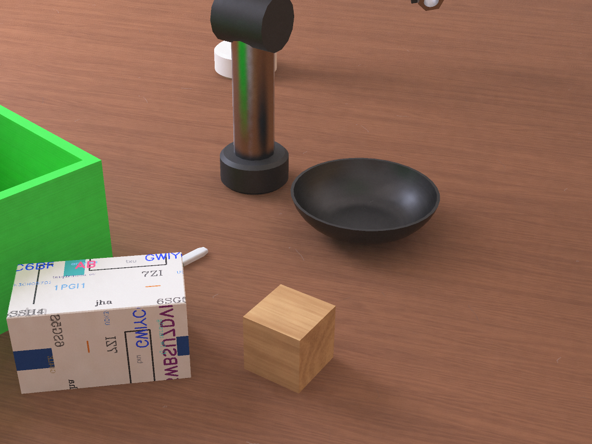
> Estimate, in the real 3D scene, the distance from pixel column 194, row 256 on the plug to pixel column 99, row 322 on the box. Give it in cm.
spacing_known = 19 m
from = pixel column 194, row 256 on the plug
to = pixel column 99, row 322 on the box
About 18.9 centimetres, going by the photo. Is 19 m a typo?
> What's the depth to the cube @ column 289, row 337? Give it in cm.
Approx. 63.6 centimetres.
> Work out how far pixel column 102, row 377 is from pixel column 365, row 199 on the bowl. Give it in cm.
Approx. 36 centimetres.
